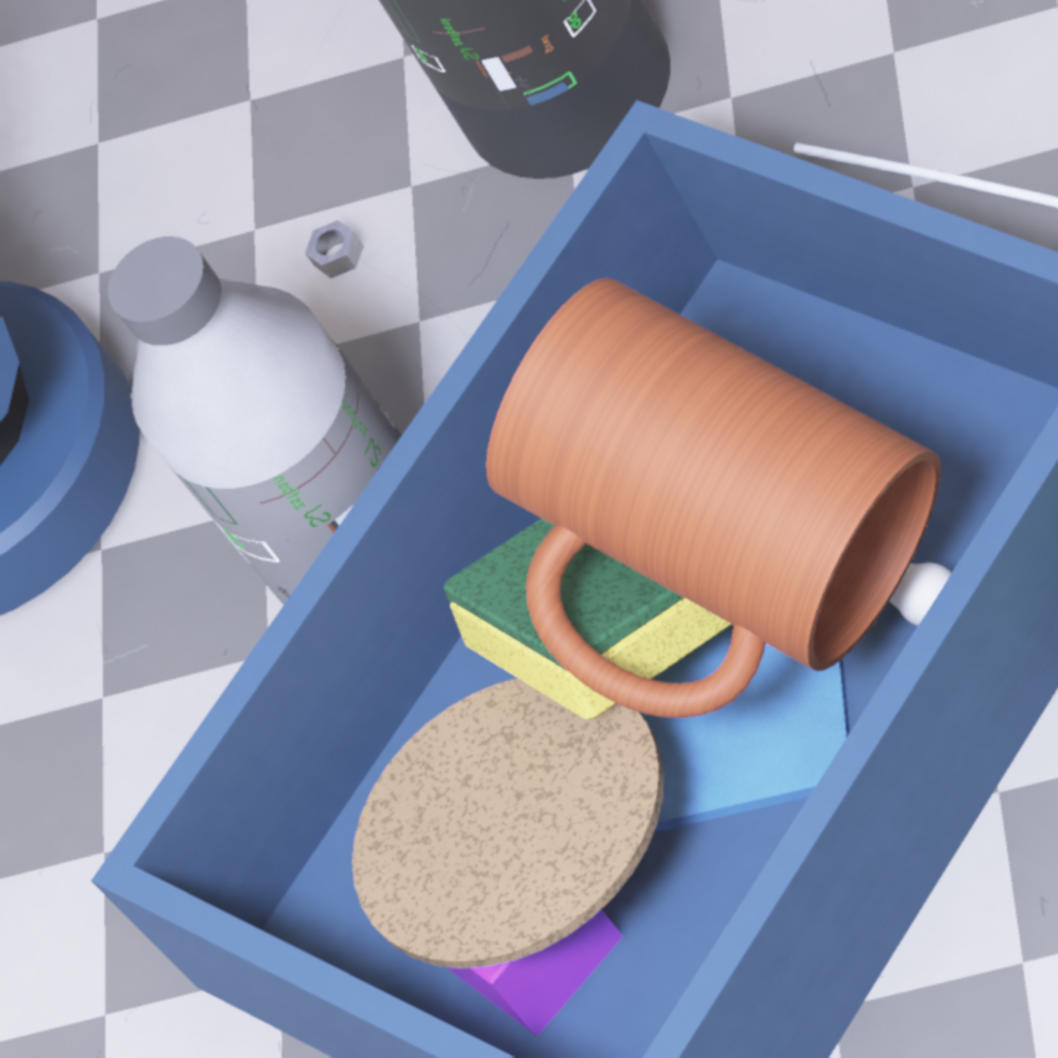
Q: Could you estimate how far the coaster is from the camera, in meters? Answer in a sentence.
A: It's 1.28 metres away.
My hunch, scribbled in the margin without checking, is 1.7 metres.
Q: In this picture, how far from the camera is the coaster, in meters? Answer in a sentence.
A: Its depth is about 1.28 metres.
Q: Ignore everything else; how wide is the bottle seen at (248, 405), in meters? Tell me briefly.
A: Maybe 0.06 metres.
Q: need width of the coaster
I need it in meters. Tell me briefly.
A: Probably around 0.1 metres.
